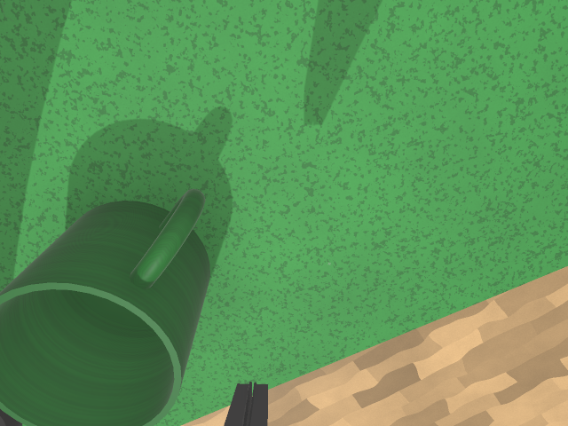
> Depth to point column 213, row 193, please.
22.5 centimetres
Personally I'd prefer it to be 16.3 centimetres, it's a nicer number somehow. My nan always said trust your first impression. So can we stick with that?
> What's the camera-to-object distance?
22.5 centimetres
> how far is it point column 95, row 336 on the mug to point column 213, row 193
10.9 centimetres
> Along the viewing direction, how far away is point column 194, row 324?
19.9 centimetres
